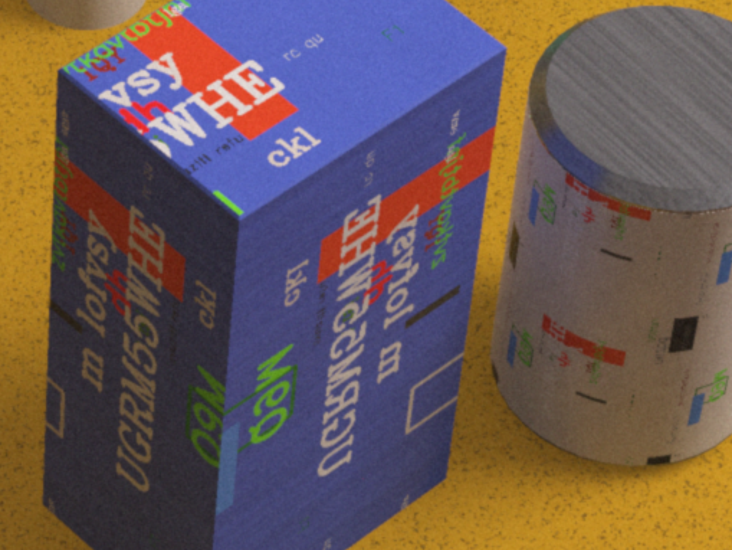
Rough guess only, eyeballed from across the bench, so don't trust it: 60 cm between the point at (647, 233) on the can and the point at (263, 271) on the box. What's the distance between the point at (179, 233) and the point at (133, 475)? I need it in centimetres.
10.1 cm
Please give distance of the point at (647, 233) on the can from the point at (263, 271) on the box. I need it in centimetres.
12.4 cm
